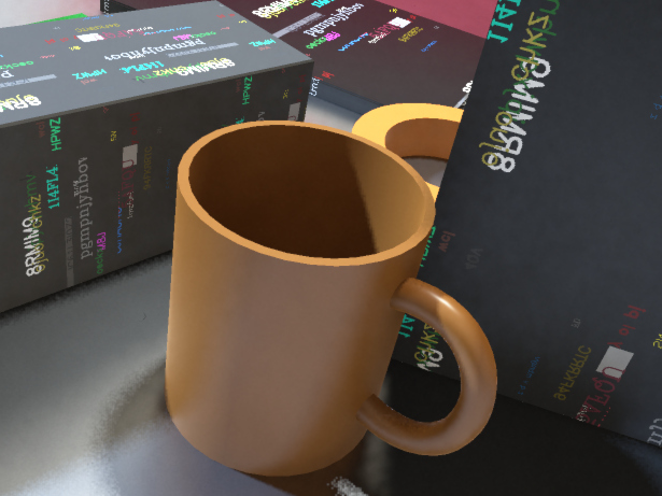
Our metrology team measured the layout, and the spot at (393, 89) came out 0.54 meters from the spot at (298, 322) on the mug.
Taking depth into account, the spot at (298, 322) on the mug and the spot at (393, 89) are 0.54 meters apart.
